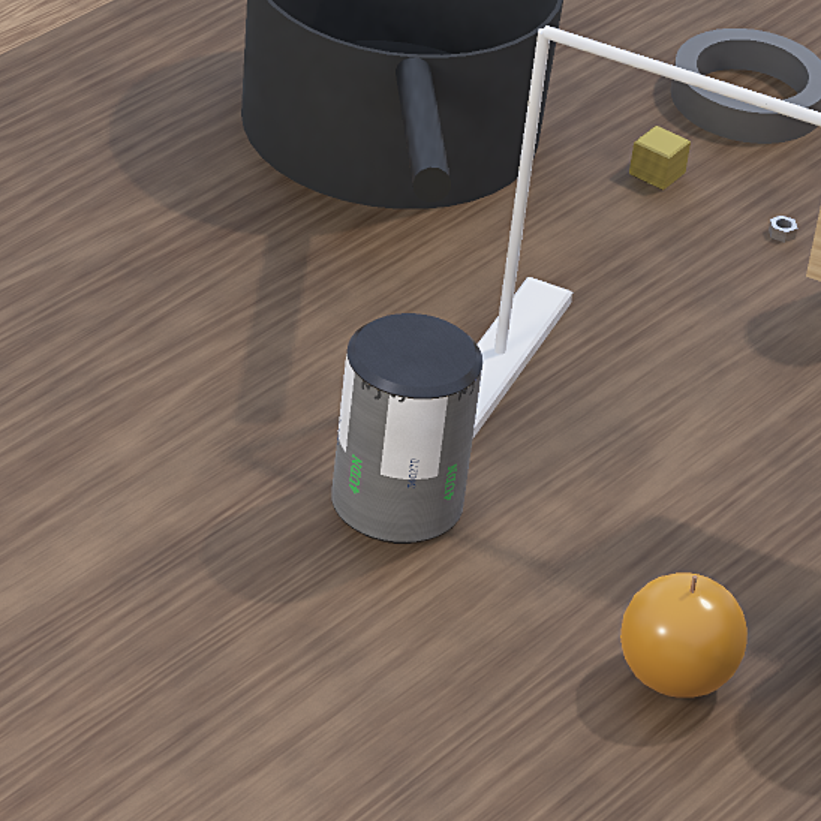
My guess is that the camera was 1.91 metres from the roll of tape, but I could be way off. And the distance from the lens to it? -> approx. 2.35 metres
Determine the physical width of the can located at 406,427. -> approx. 0.07 metres
